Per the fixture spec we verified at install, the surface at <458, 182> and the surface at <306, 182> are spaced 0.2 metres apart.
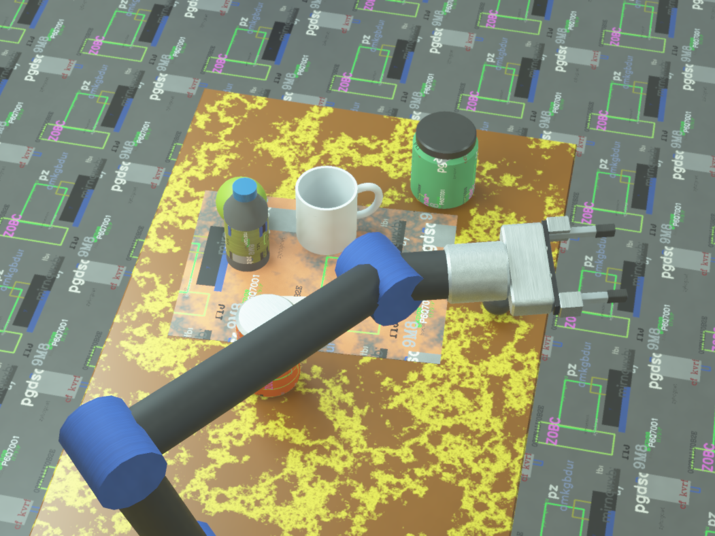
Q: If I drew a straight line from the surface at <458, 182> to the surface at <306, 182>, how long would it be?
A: Based on your figure, 0.2 metres.
